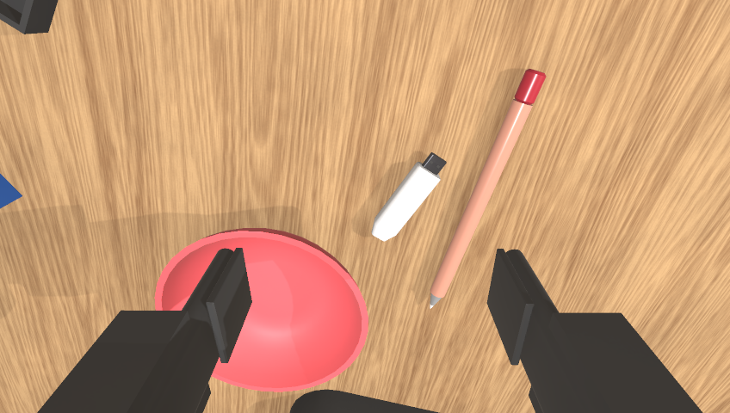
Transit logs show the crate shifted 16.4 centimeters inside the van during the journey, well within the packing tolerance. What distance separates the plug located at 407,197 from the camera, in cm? approximately 16.7 centimeters
